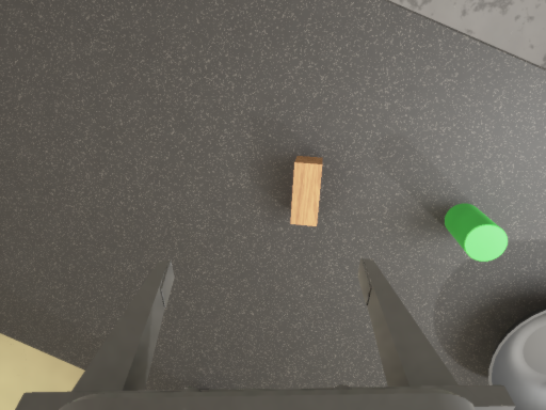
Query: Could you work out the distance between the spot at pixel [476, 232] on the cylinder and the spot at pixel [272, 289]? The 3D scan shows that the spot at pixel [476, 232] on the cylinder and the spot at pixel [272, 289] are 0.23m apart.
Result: 0.23m
